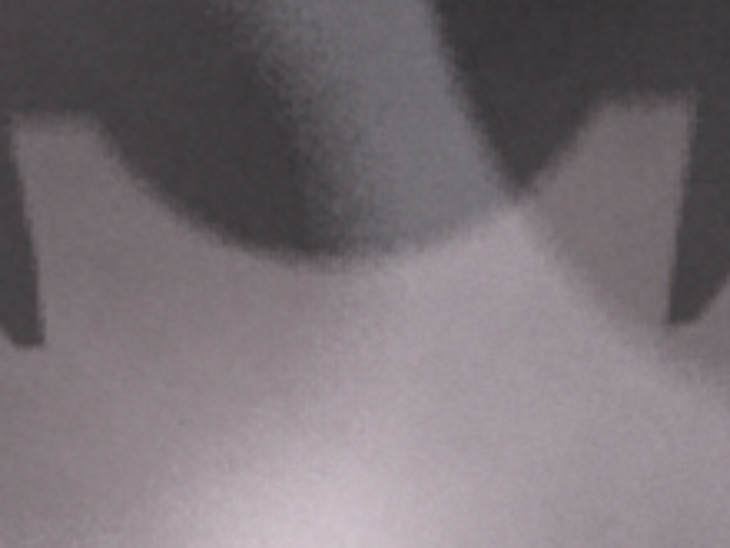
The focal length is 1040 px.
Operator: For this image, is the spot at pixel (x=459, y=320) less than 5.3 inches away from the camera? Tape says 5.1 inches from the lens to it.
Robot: yes
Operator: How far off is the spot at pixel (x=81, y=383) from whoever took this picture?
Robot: 5.1 inches.
